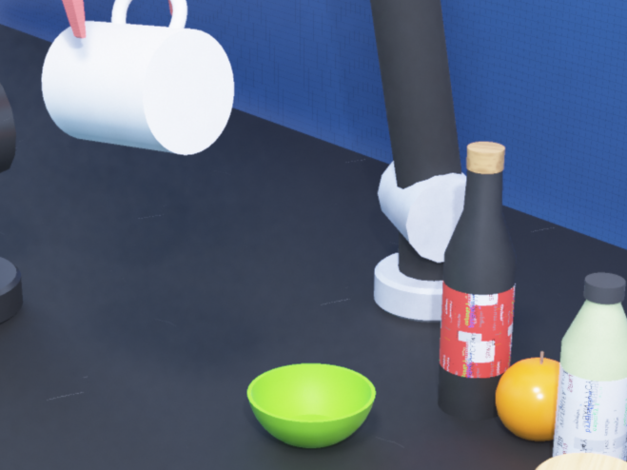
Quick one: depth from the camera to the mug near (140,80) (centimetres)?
104.9
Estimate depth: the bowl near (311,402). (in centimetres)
127.8
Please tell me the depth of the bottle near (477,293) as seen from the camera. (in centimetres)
123.1
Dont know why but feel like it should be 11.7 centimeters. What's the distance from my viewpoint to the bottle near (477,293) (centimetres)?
123.1
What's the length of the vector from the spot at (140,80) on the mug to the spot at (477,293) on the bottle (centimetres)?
34.5
